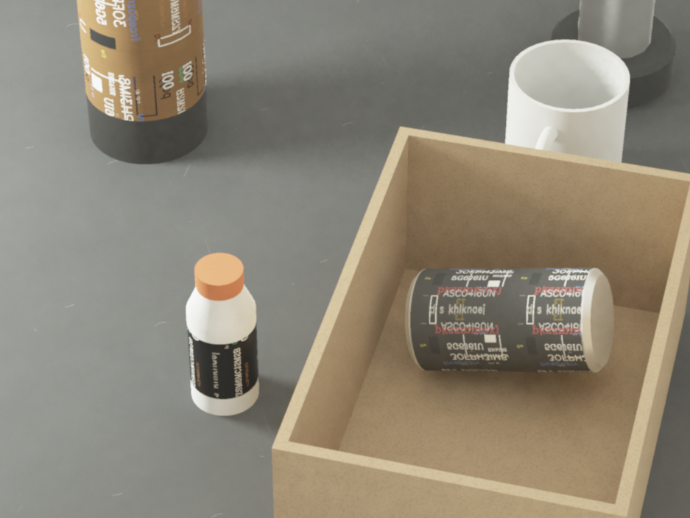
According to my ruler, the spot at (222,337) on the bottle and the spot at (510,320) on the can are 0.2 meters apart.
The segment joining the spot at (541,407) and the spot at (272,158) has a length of 0.3 meters.
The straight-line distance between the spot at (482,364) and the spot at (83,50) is 0.4 meters.
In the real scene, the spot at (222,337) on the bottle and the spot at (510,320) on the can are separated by 0.2 meters, point to point.
